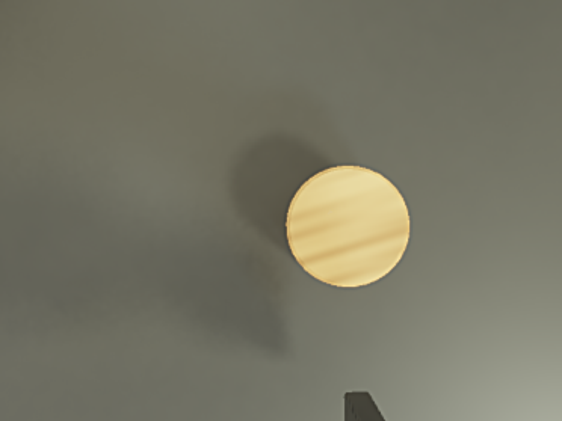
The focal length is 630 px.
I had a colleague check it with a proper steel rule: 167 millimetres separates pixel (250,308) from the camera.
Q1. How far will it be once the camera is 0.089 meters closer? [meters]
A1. 0.078

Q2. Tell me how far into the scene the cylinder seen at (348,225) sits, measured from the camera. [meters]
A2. 0.137

